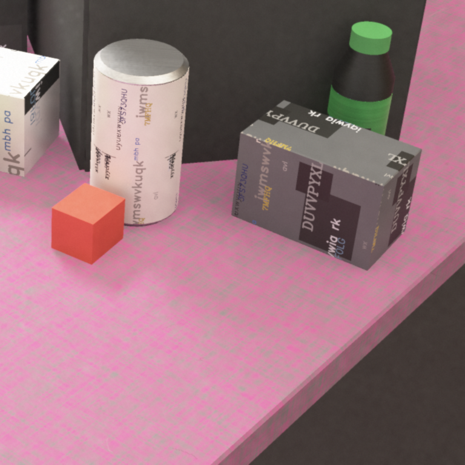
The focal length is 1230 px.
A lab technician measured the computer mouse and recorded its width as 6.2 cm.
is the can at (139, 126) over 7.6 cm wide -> No
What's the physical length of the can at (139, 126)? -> 13.4 cm
